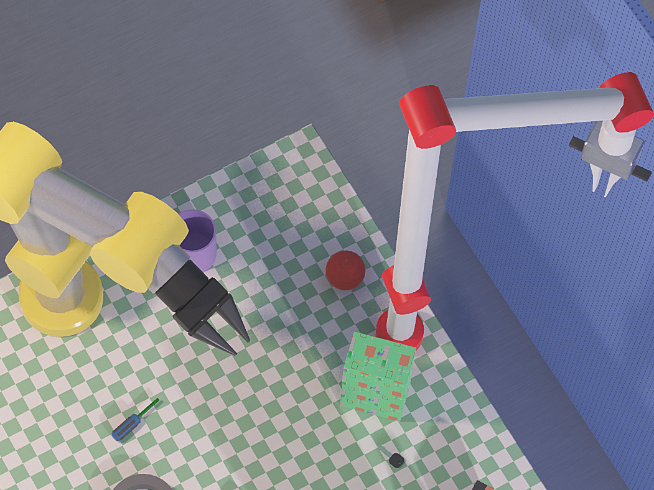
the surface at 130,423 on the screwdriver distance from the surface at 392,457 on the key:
42 cm
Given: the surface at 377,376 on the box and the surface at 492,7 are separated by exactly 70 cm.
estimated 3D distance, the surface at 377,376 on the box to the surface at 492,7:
70 cm
